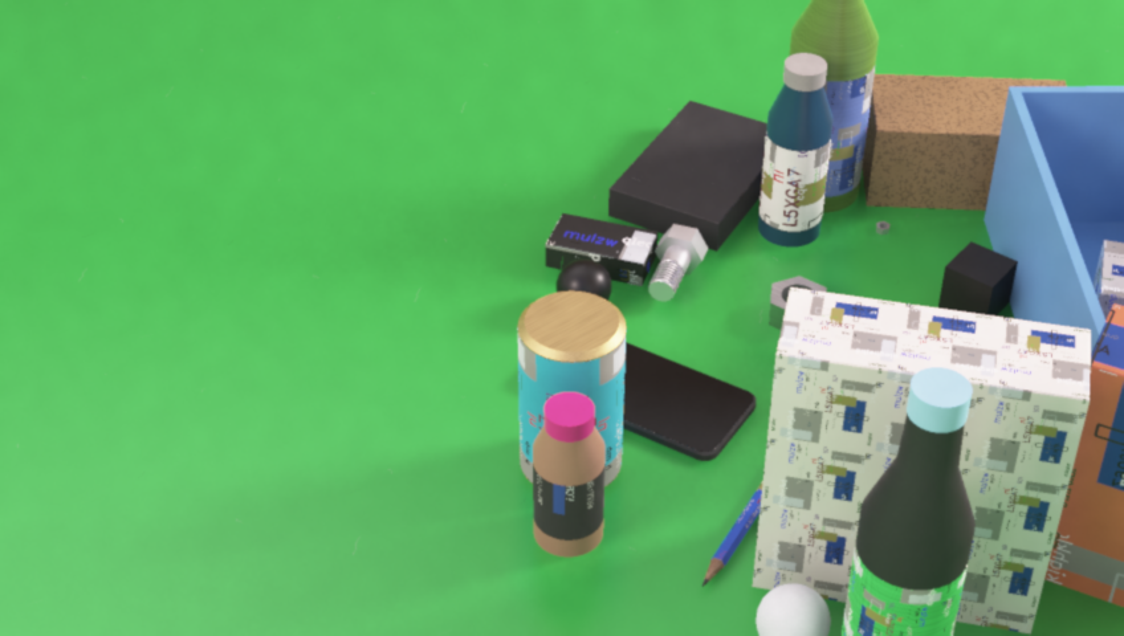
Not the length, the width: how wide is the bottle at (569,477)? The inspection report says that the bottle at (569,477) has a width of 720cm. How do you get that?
720cm can't be right, so I'll go by the picture.
Depth ~ 109.3 cm
Edge pixels: (533, 474), (603, 474)
Apparent span = 603 - 533 = 70 px
Focal length ~ 1830 px
Physical span = depth * apparent span / focal length = 109.3 * 70 / 1830 = 4.2 cm
